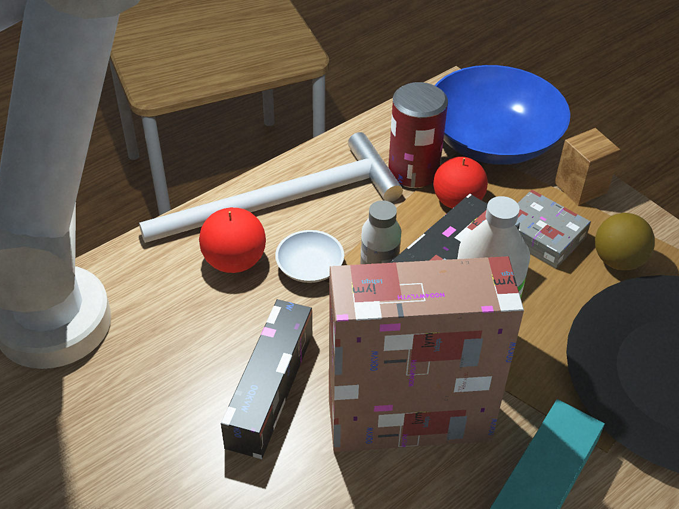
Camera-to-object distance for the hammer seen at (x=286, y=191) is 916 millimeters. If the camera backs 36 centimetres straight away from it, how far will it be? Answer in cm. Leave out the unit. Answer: 127.6
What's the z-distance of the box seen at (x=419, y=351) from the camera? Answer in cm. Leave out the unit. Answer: 65.2
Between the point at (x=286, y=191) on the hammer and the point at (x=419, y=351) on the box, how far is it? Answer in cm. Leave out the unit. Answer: 31.2
